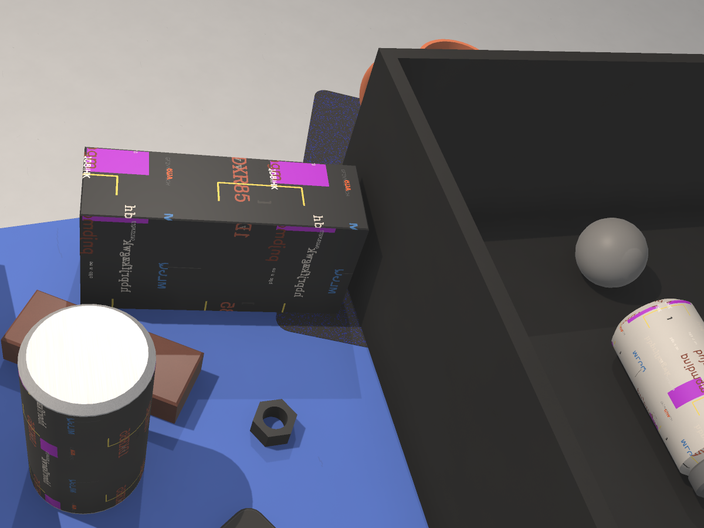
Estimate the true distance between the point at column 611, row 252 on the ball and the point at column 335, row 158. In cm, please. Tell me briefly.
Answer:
Approximately 24.1 centimetres.
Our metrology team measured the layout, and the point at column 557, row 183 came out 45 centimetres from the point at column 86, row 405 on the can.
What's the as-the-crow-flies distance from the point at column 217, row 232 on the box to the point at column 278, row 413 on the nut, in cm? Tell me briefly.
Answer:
12.4 centimetres
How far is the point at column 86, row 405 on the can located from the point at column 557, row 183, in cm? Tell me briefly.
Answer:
The stated value is 45 centimetres.
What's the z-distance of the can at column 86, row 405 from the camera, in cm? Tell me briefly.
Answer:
40.7 centimetres from the camera.
